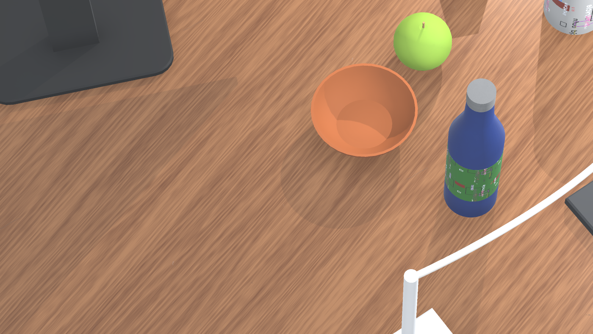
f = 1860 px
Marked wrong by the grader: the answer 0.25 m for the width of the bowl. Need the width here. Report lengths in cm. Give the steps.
Depth ≈ 211.2 cm
Edges: (329, 145), (399, 75)
Size in pixels = √((399 − 329)² + (145 − 75)²) = 99 px
True size = depth × size in pixels ÷ focal length = 211.2 × 99 ÷ 1860 = 11.2 cm
